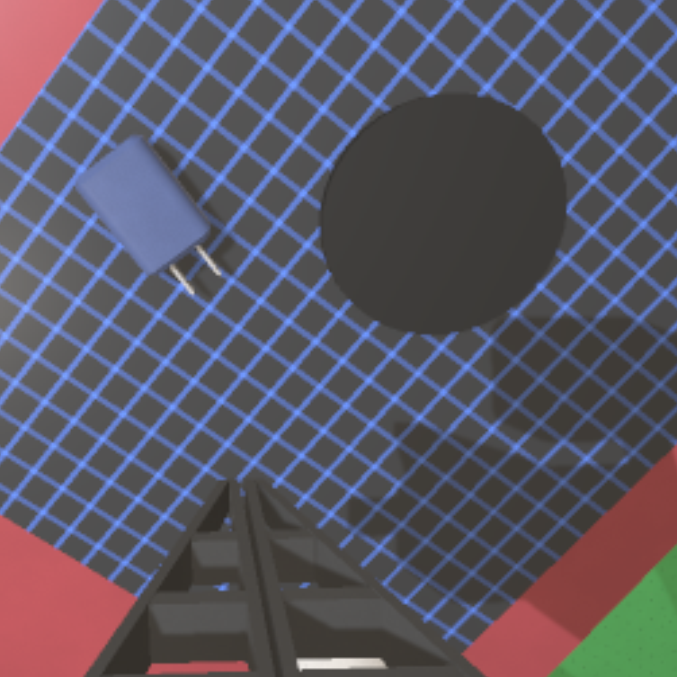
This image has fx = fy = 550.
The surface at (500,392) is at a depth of 28.3 centimeters.
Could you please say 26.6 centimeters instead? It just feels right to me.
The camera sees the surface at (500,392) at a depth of 28.3 centimeters.
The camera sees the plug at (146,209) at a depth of 18 centimeters.
